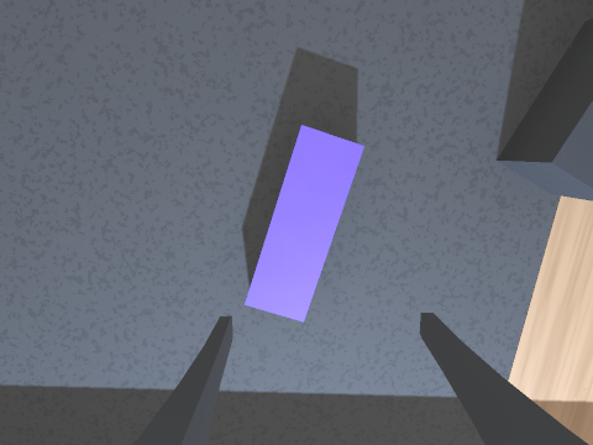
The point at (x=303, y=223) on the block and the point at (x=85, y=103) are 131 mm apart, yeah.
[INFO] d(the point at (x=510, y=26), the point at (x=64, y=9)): 230 mm.
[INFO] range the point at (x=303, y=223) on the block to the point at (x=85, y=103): 131 mm.
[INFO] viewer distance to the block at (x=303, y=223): 199 mm.
